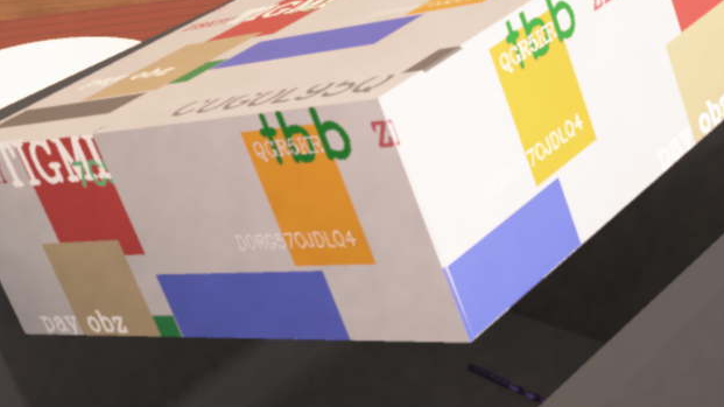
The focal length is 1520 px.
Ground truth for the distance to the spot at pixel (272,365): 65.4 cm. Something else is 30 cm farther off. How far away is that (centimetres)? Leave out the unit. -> 95.4
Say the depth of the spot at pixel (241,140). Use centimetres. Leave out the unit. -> 39.7
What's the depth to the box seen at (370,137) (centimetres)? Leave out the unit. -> 36.5
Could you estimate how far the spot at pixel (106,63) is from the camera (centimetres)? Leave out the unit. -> 55.3
